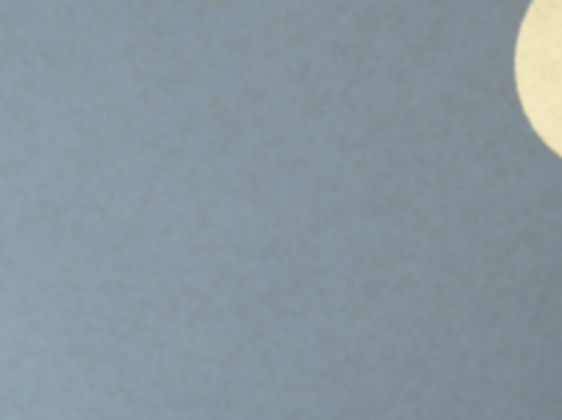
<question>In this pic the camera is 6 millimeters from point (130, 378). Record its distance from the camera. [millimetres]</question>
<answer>I think there's been a mix-up: it looks like 488 millimeters, not 6 millimeters.</answer>
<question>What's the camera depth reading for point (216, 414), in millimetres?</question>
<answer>approx. 491 millimeters</answer>
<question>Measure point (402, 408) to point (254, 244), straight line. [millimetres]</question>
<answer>approx. 110 millimeters</answer>
